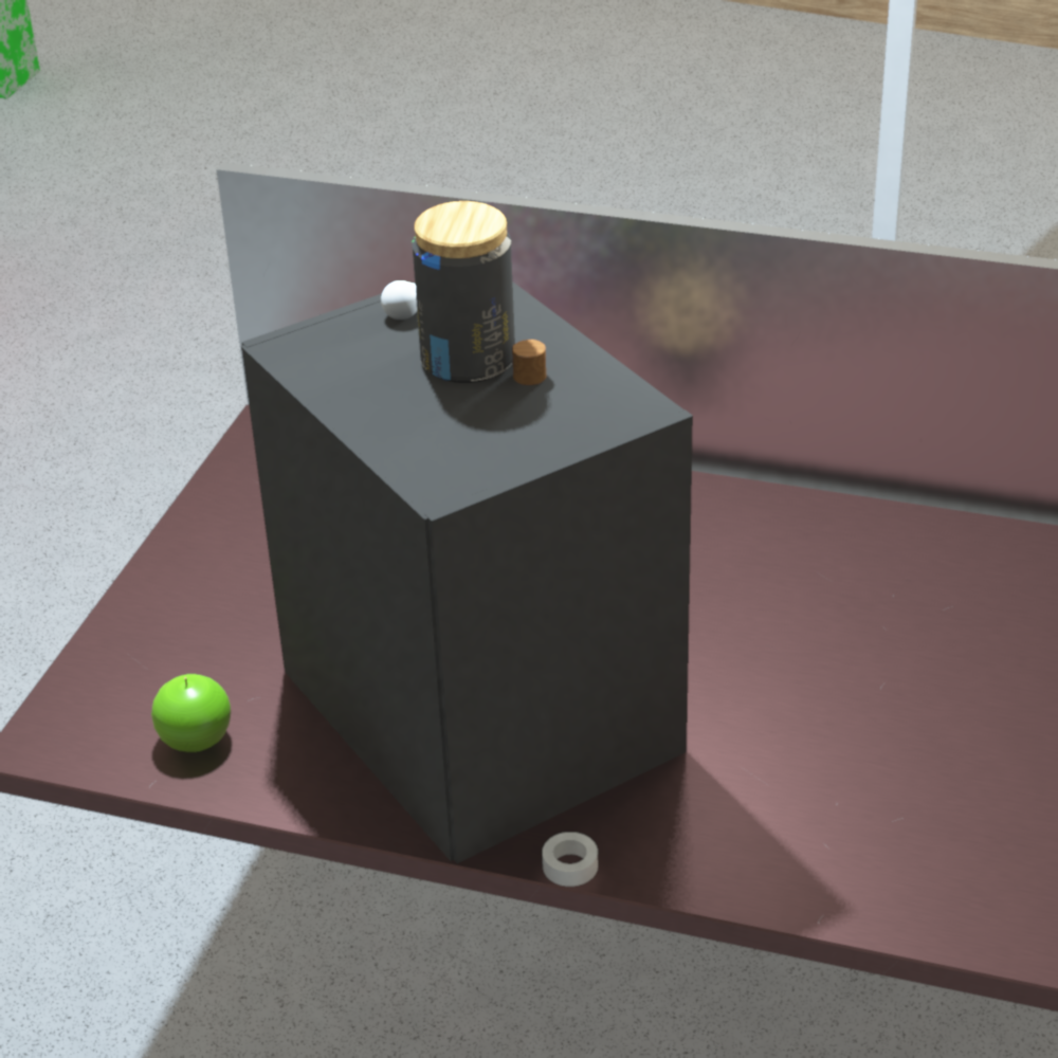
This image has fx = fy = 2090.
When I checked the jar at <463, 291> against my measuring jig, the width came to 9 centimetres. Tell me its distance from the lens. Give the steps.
Actual size ≈ 9.0 cm (your figure)
Edges: (416, 295), (512, 289)
Apparent size = sqrt((512 - 416)^2 + (295 - 289)^2) = 96 px
Depth = focal length * actual size / apparent size = 2090 * 9.0 / 96 = 195.9 cm
